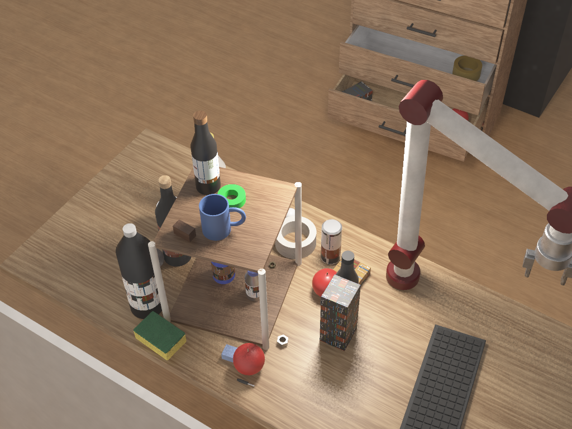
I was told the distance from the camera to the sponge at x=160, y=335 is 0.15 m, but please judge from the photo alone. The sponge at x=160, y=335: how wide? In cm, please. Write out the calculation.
Depth ~ 212.6 cm
Edge pixels: (150, 348), (169, 322)
Size in pixels = sqrt((169 - 150)**2 + (348 - 322)**2) = 32 px
Focal length ~ 860 px
Real size = depth * size in pixels / focal length = 212.6 * 32 / 860 = 7.9 cm
